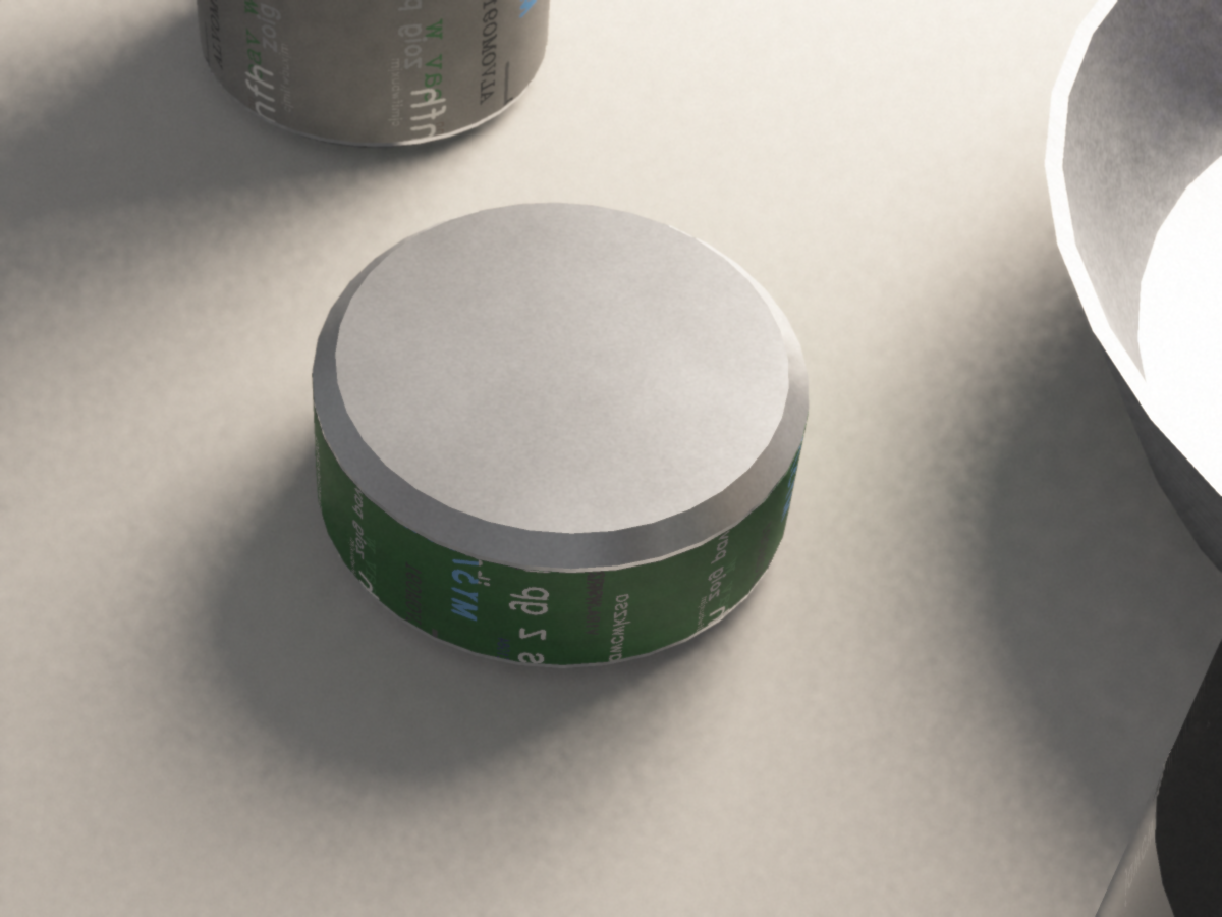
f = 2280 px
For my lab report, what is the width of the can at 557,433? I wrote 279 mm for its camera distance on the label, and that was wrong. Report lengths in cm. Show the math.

Distance from the camera ~ 38.1 cm
Edges: (315, 435), (803, 435)
Span in the image = 803 - 315 = 488 px
True span = distance from the camera * span in the image / focal length = 38.1 * 488 / 2280 = 8.2 cm
